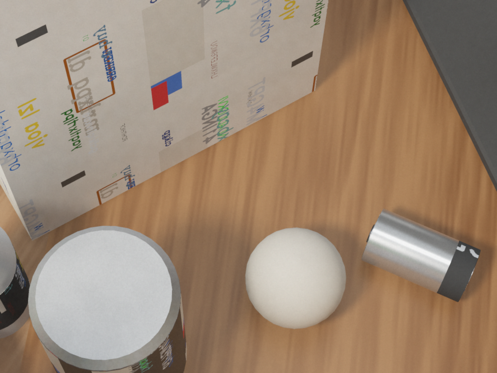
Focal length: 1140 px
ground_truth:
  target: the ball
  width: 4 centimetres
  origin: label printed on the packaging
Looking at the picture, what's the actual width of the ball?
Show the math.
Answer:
Physical size ≈ 4.0 cm (your figure)
So the width is 4.0 cm.
